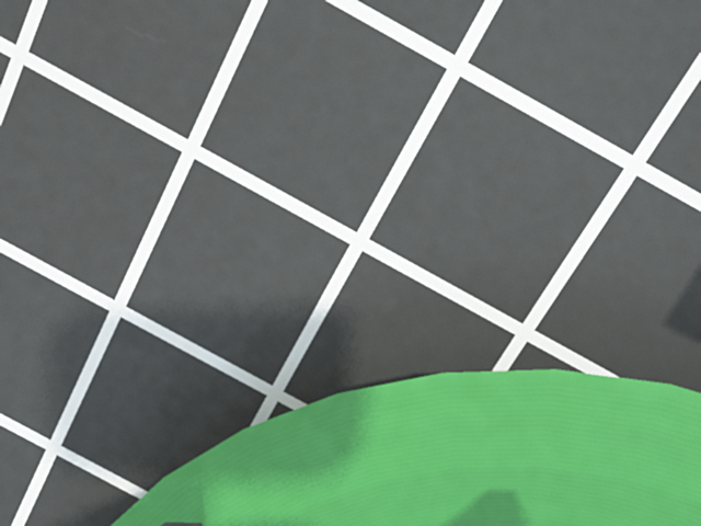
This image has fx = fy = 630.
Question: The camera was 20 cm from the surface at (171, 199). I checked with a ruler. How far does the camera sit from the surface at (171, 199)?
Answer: 20 cm

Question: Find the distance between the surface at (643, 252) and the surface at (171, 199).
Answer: 15 cm

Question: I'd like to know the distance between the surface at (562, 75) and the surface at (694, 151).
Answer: 4 cm

